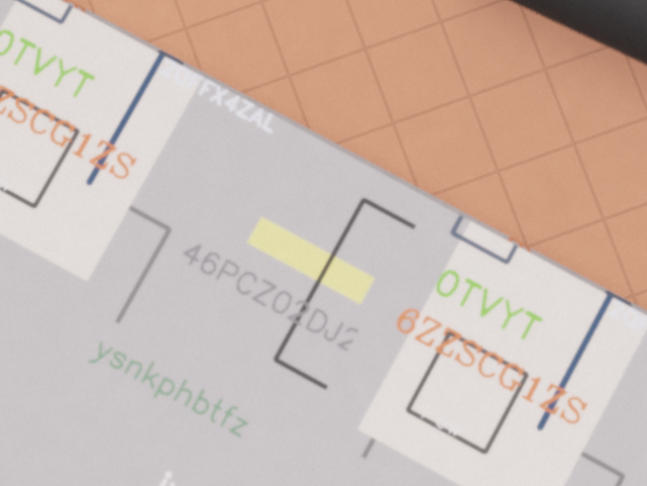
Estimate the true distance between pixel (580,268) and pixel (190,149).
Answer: About 8.8 inches
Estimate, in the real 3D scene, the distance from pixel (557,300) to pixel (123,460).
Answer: About 2.4 inches
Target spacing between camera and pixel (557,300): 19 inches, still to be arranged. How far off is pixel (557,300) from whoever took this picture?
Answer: About 12.6 inches
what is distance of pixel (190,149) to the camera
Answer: About 12.7 inches
